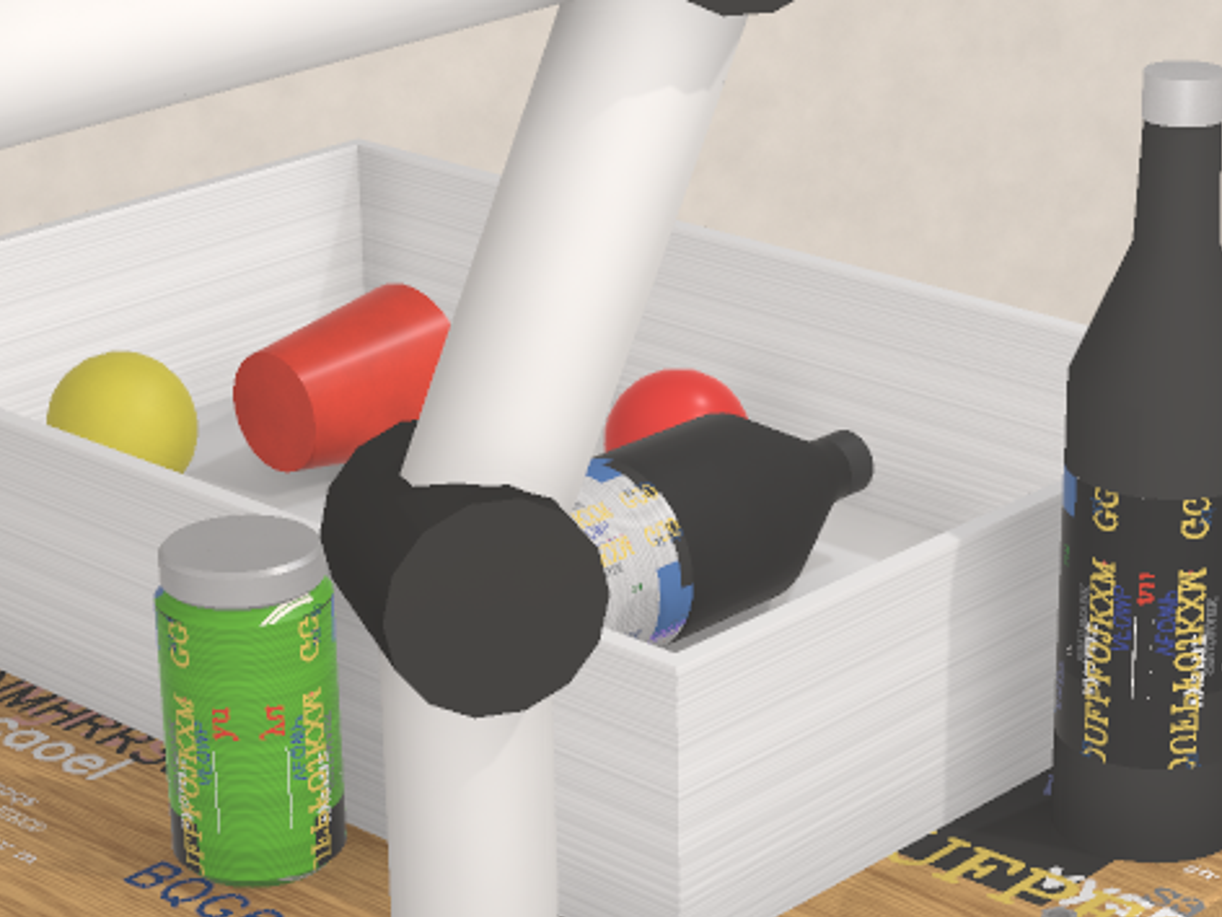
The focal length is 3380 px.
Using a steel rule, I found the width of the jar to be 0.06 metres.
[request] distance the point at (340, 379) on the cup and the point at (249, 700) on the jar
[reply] Roughly 0.38 metres.
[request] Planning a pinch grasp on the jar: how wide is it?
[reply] 0.06 metres.
